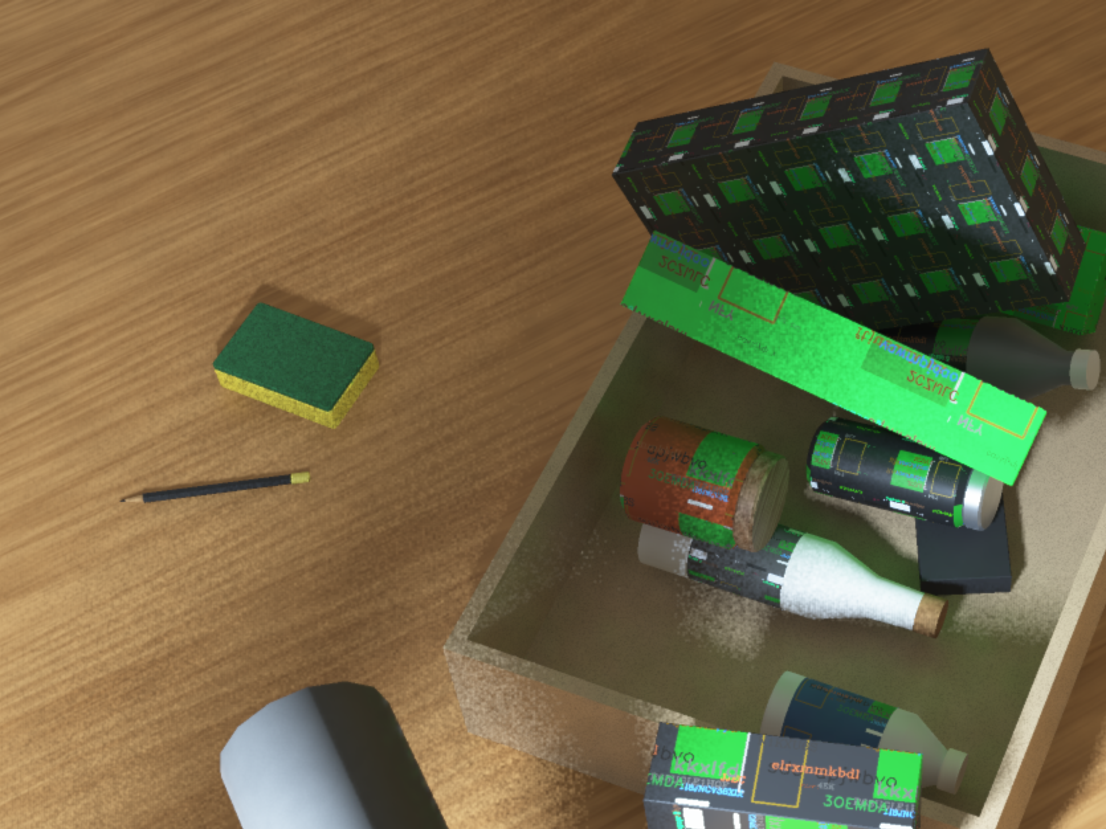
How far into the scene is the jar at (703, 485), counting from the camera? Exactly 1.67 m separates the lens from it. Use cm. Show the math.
Depth ~ 167.0 cm (your figure)
Answer: 167.0 cm
